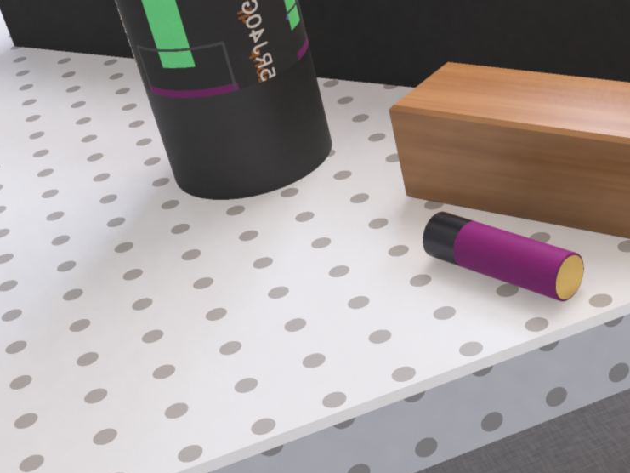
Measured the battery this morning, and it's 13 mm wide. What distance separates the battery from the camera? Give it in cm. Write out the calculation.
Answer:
True size: about 1.3 cm (as stated)
Endpoints: (495, 278), (510, 232)
Size in pixels = sqrt((510 - 495)^2 + (278 - 232)^2) = 48 px
Focal length: about 1160 px
Depth = focal length * true size / size in pixels = 1160 * 1.3 / 48 = 31.4 cm
